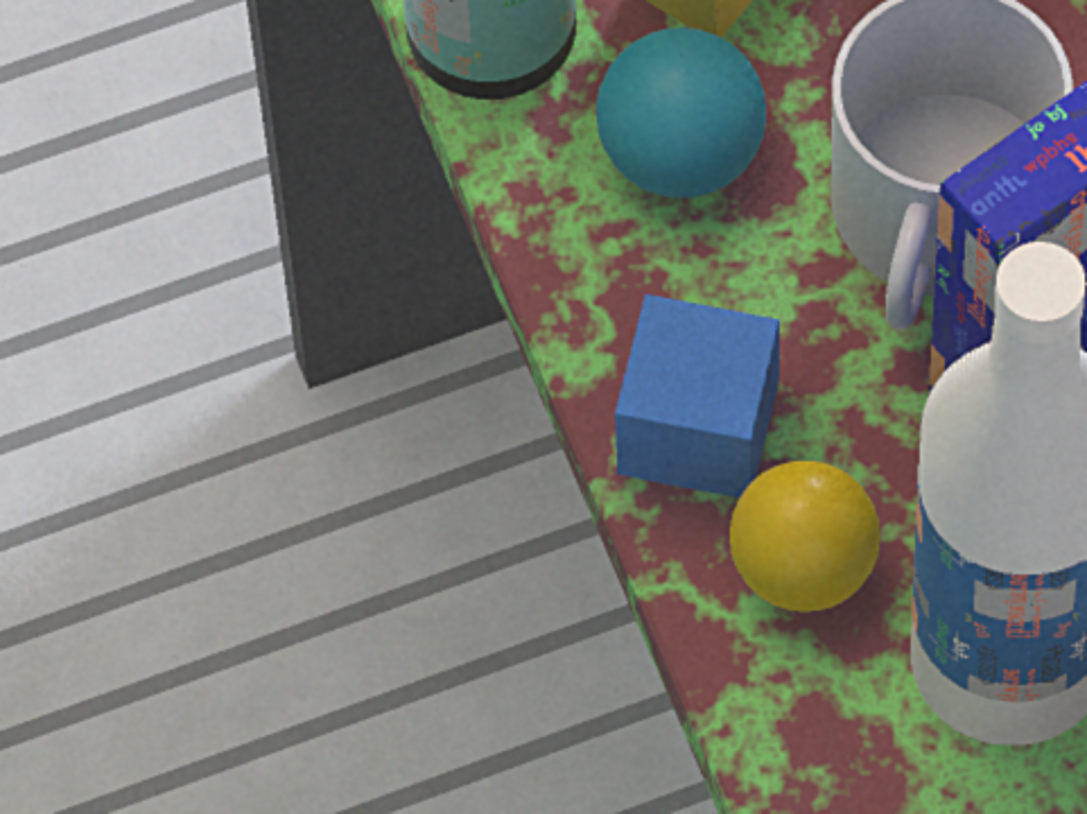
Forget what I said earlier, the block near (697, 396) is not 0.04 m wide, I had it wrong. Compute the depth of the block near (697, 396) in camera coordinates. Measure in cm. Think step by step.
Real size ≈ 5.7 cm
Edges: (624, 382), (770, 411)
Apparent size = √((770 - 624)² + (411 - 382)²) = 149 px
Focal length ≈ 6310 px
Distance = focal length · real size / apparent size = 6310 · 5.7 / 149 = 241.4 cm
